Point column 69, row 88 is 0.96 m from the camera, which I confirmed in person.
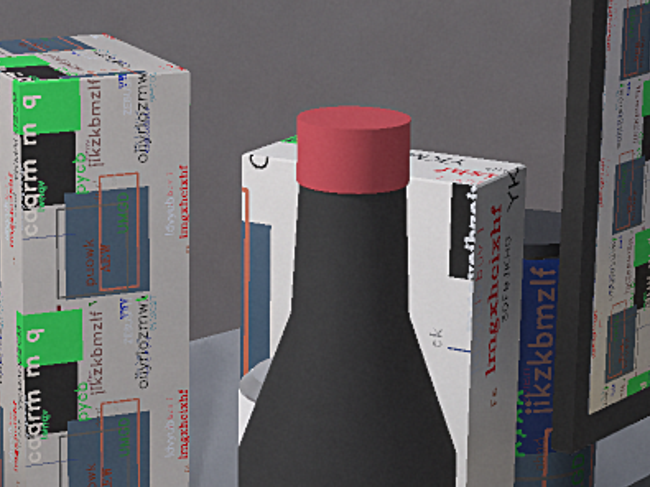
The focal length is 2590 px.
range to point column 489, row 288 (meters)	0.88
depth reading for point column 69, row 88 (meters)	0.96
